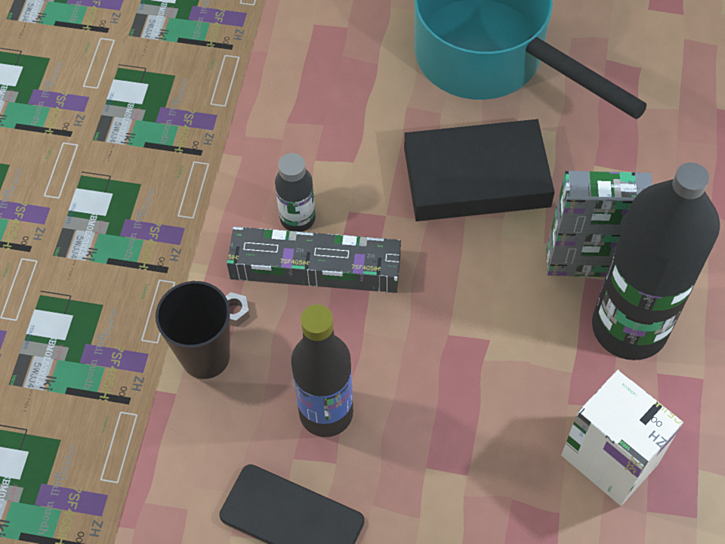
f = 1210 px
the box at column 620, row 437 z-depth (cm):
118.8
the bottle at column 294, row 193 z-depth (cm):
137.6
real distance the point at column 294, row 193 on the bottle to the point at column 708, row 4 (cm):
64.1
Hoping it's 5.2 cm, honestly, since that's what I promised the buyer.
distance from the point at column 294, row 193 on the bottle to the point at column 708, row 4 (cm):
64.1
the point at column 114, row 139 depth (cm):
237.2
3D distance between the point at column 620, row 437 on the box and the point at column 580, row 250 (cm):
25.5
